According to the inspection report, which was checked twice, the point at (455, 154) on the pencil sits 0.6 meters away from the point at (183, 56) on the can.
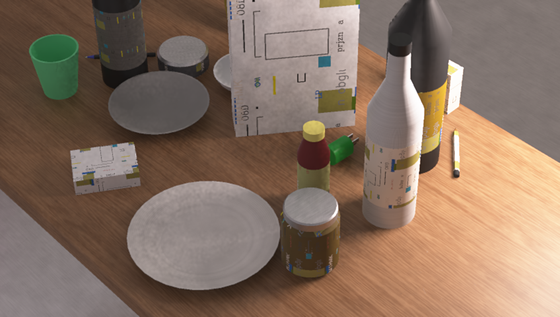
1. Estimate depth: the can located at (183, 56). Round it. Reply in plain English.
2.4 meters.
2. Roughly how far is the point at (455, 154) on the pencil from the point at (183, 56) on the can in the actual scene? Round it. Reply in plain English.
It's 0.6 meters, as stated.
